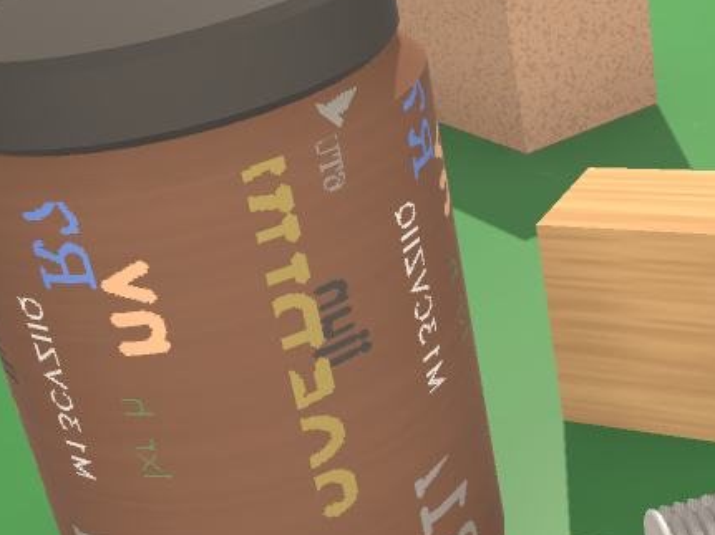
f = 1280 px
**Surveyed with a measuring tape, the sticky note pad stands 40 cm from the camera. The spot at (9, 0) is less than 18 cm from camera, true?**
no

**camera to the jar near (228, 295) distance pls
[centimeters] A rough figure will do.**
19 cm

